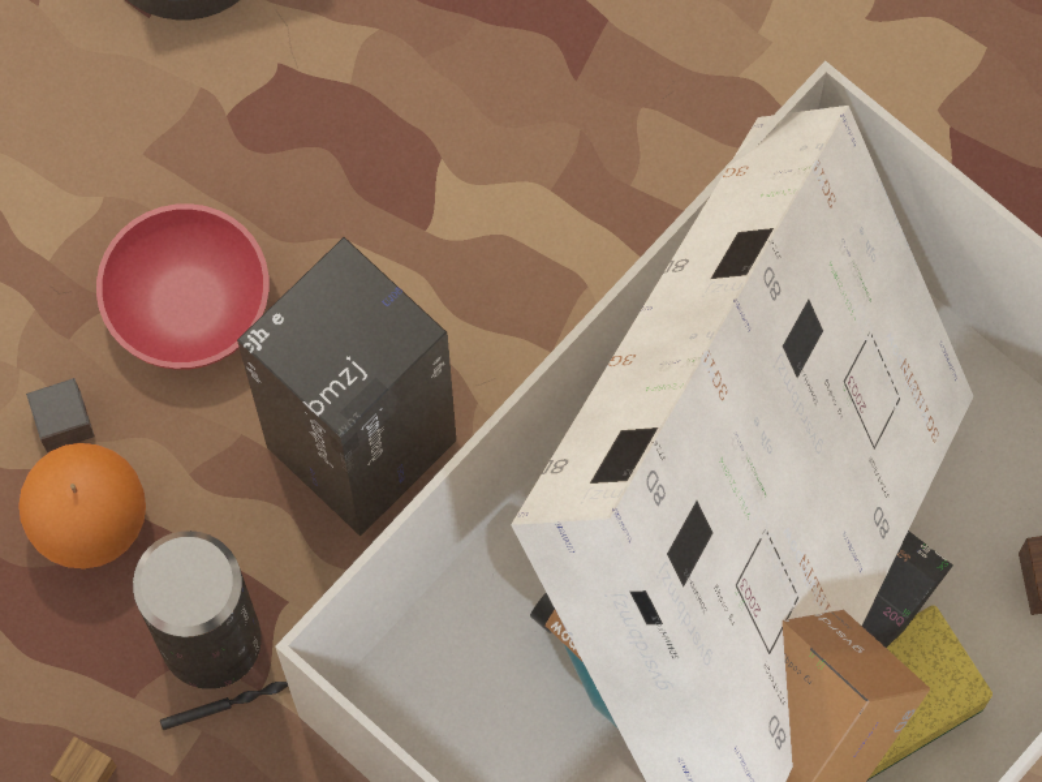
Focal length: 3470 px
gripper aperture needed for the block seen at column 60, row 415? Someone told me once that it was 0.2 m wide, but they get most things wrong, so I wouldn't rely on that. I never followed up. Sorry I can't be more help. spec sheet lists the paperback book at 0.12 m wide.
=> 0.03 m.
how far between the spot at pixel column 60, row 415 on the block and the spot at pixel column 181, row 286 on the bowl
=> 0.1 m.
